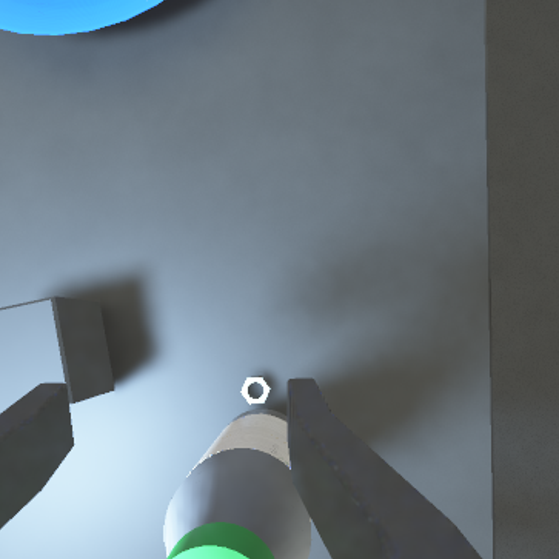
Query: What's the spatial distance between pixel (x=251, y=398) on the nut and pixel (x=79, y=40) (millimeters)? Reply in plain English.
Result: It's about 217 mm.
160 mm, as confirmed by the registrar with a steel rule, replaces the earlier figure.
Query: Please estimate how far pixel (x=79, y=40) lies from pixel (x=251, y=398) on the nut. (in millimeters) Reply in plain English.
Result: 160 mm
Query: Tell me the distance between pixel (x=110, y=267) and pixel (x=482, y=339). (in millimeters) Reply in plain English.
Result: Straight line: 146 mm.
